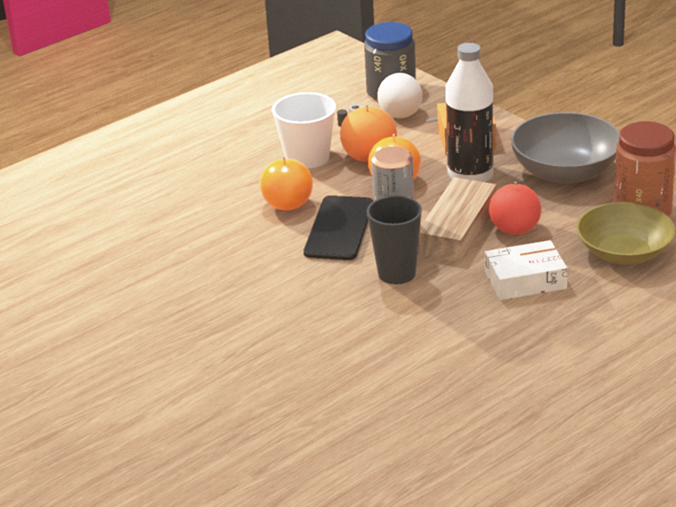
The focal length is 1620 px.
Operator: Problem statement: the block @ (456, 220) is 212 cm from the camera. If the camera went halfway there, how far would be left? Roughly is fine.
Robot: 106 cm.
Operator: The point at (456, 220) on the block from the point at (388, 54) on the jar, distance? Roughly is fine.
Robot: About 40 cm.
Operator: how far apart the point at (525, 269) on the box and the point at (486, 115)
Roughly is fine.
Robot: About 28 cm.
